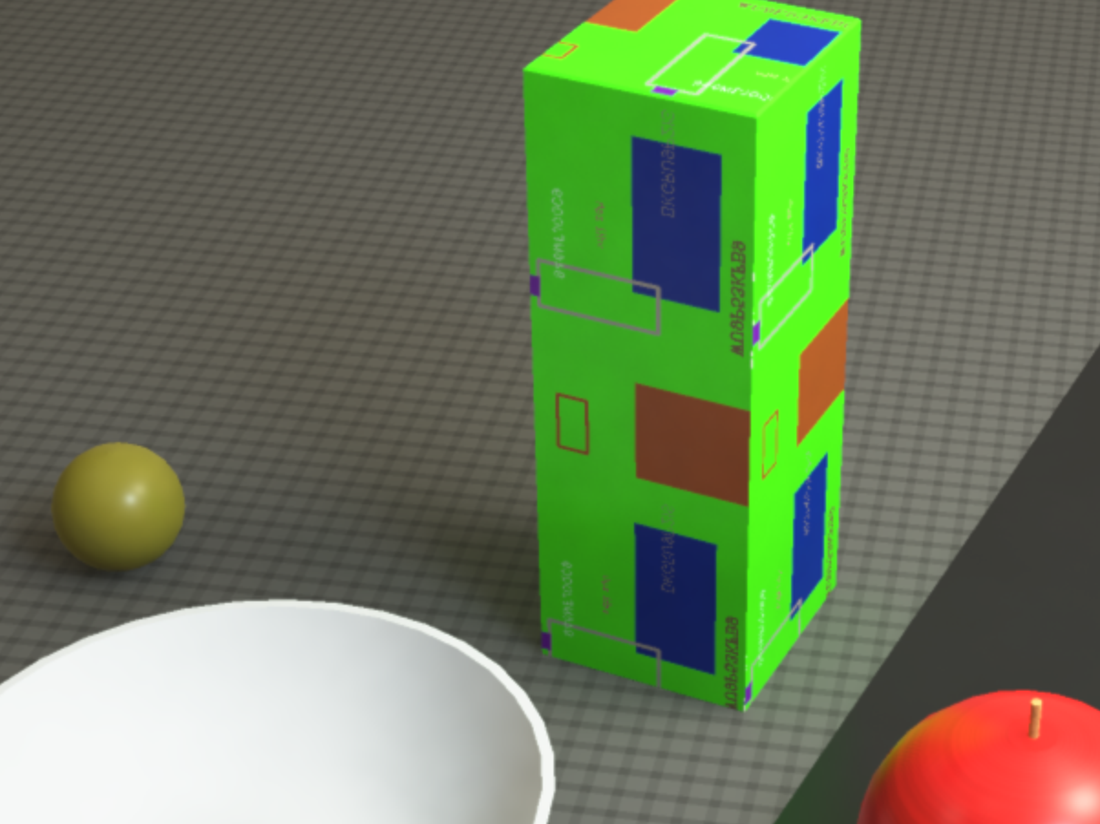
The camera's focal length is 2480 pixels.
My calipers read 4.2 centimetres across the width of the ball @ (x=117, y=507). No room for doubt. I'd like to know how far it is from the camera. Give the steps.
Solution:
Actual size = 4.2 cm (your figure)
Opposite edges: (52, 507), (183, 507)
Size in the image = 183 - 52 = 131 px
Distance = focal length * actual size / size in the image = 2480 * 4.2 / 131 = 79.5 cm
